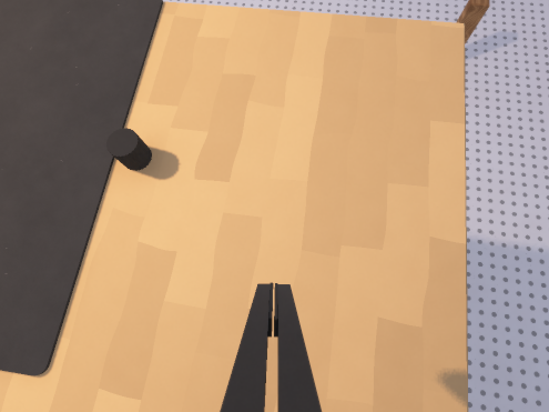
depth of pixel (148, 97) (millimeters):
313
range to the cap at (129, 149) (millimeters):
261
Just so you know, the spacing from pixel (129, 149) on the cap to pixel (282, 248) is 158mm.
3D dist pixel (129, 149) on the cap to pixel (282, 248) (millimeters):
158
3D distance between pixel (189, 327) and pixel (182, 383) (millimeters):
41
